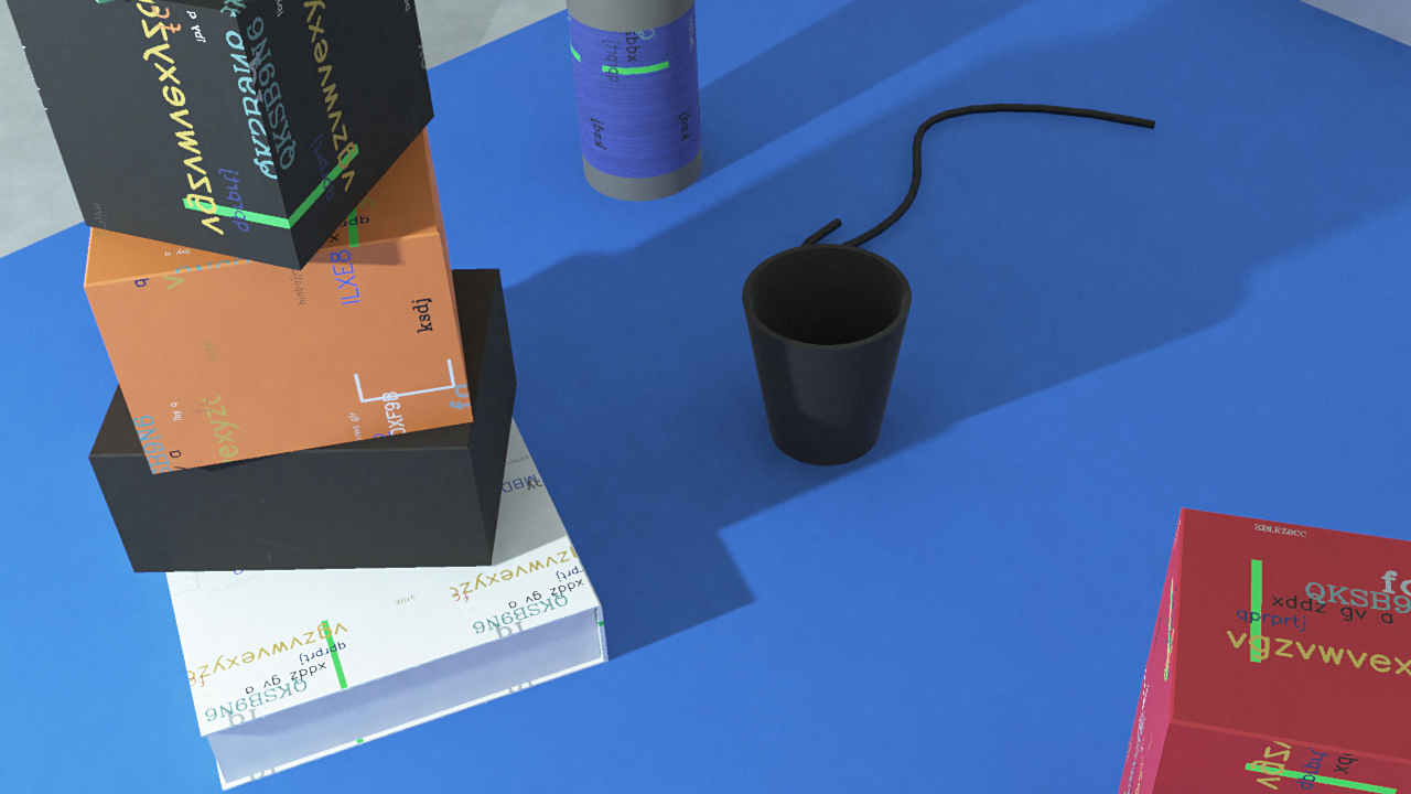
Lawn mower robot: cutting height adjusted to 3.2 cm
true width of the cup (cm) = 6.4
